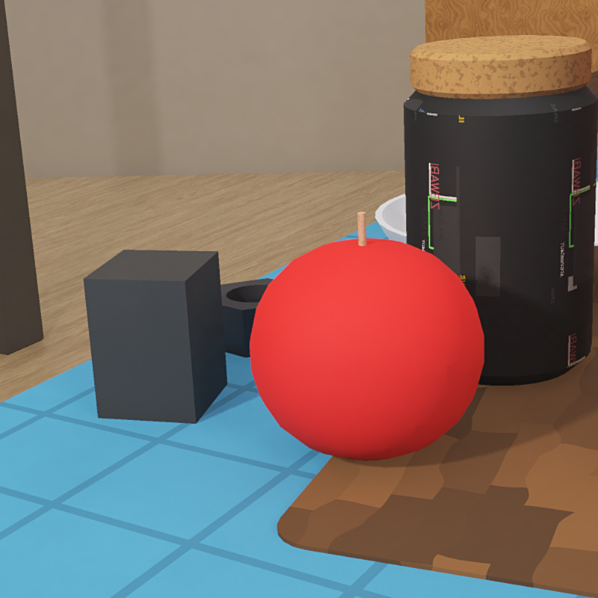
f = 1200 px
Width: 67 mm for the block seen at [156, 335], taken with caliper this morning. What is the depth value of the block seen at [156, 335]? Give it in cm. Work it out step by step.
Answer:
Physical size ~ 6.7 cm (your figure)
Edge pixels: (89, 341), (224, 332)
Size in the image = sqrt((224 - 89)**2 + (341 - 332)**2) = 135 px
Depth = focal length * physical size / size in the image = 1200 * 6.7 / 135 = 59.6 cm
